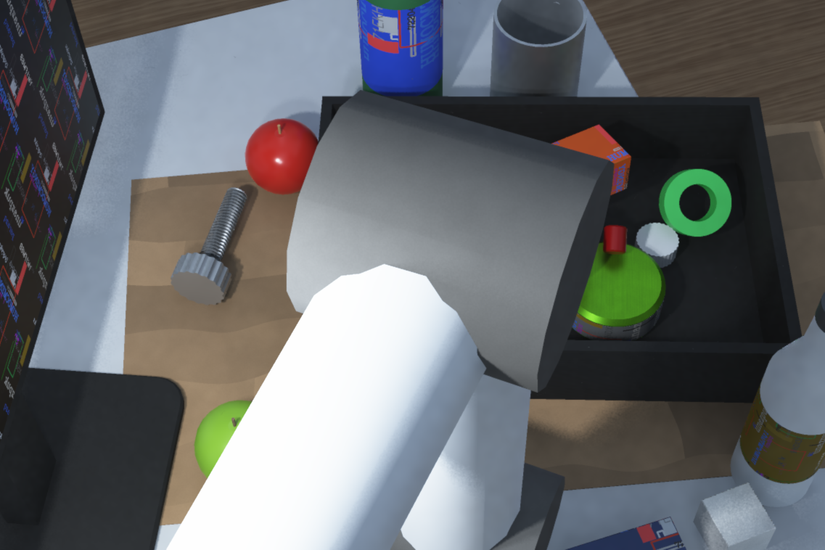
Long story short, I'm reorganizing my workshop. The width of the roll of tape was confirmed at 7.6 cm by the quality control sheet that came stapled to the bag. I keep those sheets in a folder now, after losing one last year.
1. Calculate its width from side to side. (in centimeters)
7.6 cm
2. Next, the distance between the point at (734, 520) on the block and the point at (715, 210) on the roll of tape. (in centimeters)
~35.1 cm
